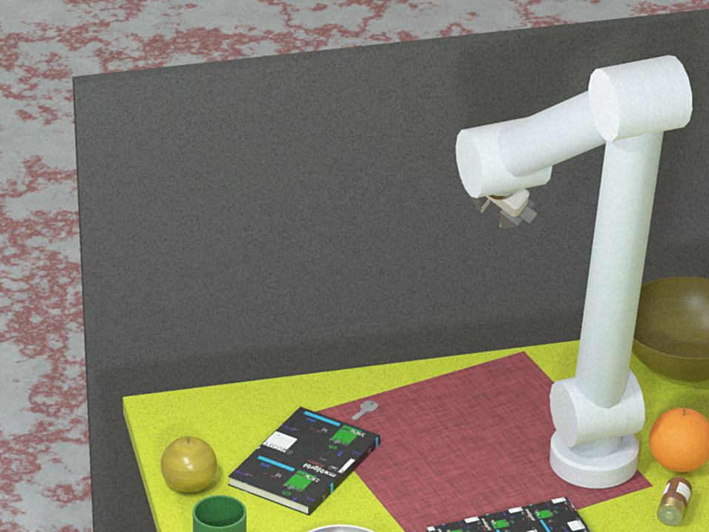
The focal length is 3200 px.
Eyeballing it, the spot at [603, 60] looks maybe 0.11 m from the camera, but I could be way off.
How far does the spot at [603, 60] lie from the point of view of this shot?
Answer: 4.45 m
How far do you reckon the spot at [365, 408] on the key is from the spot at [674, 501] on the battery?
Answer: 0.45 m
